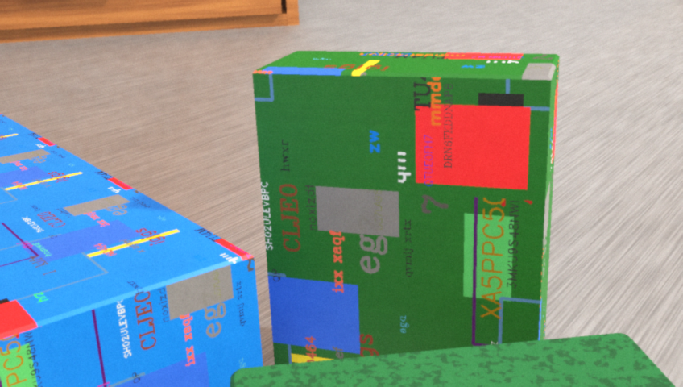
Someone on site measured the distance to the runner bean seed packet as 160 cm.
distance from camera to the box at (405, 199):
20 cm
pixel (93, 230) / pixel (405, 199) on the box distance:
8 cm
